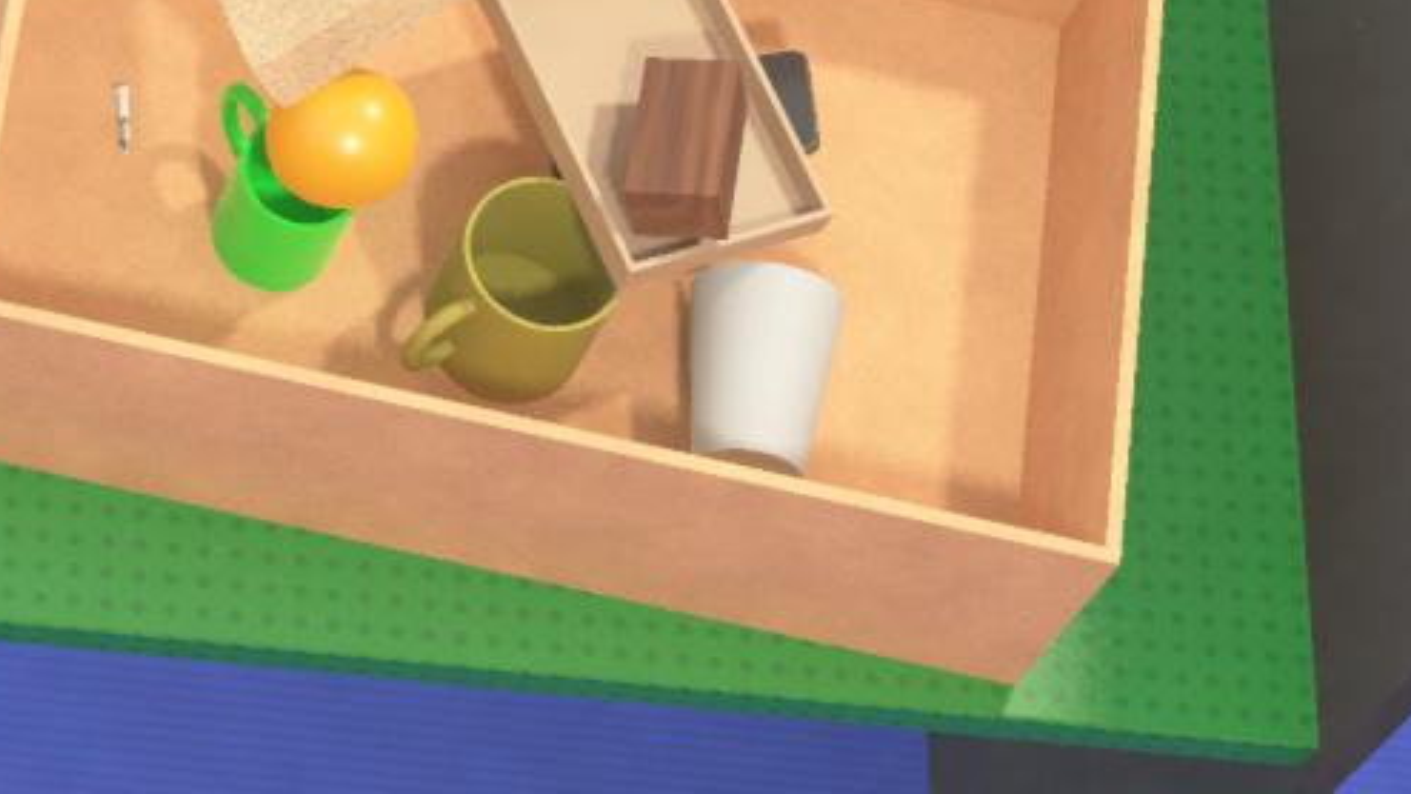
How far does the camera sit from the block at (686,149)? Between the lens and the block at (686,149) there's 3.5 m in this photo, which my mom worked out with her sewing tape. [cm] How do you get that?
Depth = 350.0 cm (from the question)
There's nothing to calculate: the depth is 350.0 cm.
